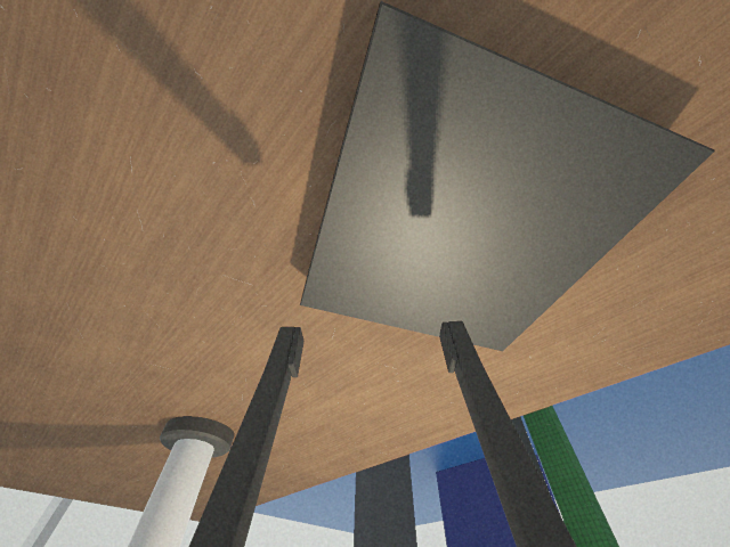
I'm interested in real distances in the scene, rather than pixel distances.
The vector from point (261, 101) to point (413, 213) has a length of 97 mm.
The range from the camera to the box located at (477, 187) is 149 mm.
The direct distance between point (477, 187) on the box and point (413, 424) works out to 343 mm.
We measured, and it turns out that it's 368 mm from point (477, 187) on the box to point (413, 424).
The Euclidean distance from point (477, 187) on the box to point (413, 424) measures 368 mm.
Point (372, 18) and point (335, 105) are 41 mm apart.
